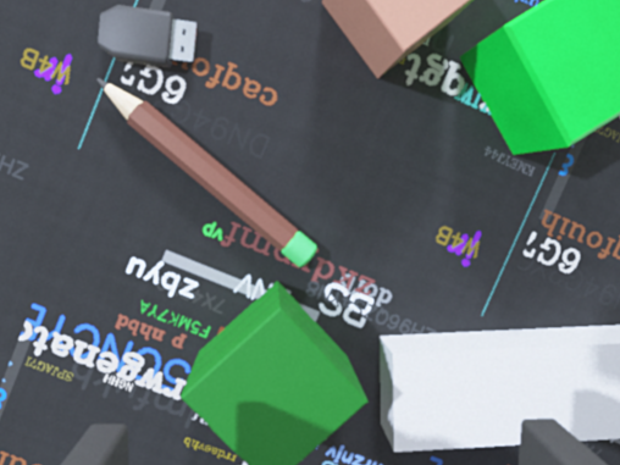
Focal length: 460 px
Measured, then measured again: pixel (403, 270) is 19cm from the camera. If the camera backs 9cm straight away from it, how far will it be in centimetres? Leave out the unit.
28
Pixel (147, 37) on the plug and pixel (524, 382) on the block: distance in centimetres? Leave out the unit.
18.9
